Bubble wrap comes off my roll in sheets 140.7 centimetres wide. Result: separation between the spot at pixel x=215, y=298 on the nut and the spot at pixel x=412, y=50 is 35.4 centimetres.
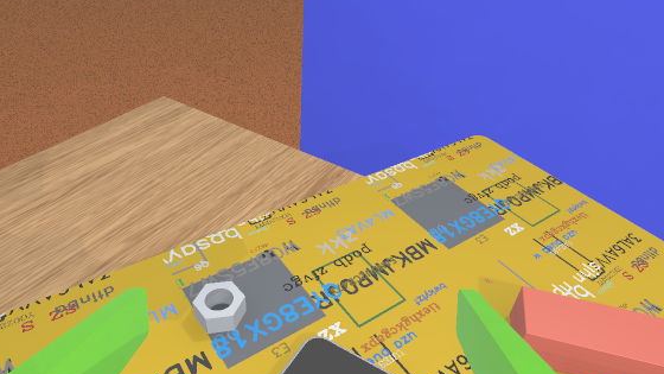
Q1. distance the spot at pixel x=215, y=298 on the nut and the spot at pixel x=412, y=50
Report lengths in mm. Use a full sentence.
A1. In the real scene, the spot at pixel x=215, y=298 on the nut and the spot at pixel x=412, y=50 are separated by 354mm, point to point.

